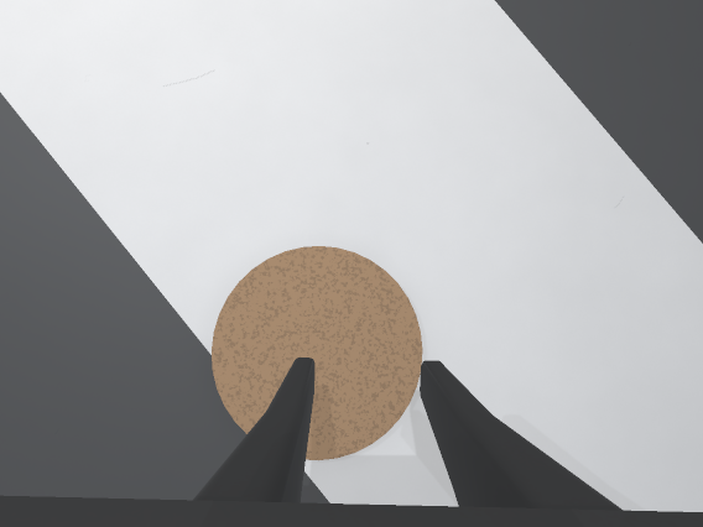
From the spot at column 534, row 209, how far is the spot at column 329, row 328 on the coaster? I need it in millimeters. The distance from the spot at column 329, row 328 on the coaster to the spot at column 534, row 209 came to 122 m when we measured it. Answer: It looks closer to 122 mm, so I'd double-check that 122 m.
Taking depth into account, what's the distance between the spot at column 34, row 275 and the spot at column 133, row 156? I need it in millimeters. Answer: Roughly 71 mm
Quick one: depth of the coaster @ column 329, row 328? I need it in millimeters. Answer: Roughly 207 mm
